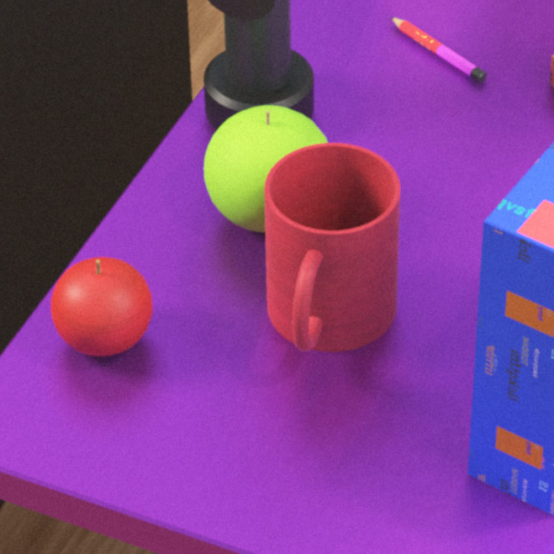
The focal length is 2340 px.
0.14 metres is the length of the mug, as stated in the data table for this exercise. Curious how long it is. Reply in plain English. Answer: Along its longest axis, the mug measures 0.14 metres.
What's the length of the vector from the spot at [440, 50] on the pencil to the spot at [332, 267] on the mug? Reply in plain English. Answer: Between the spot at [440, 50] on the pencil and the spot at [332, 267] on the mug, the distance is 0.33 metres.
